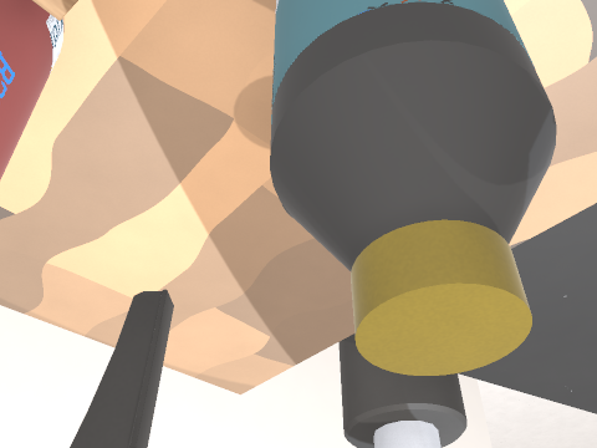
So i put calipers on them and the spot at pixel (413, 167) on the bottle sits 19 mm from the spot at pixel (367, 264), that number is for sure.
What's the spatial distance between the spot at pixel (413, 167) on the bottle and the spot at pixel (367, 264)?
19 mm
